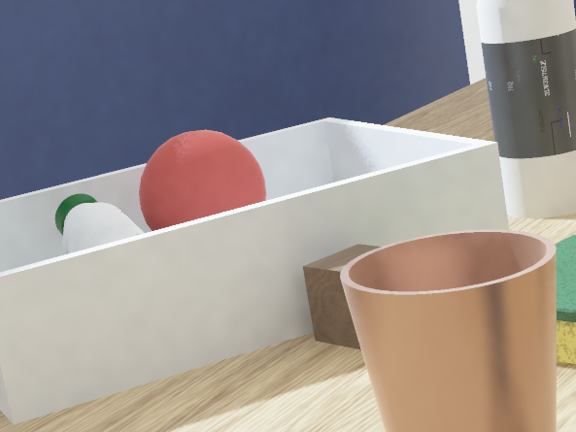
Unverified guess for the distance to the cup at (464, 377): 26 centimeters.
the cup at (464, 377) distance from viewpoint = 45.7 centimeters
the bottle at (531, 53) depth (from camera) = 86.1 centimeters
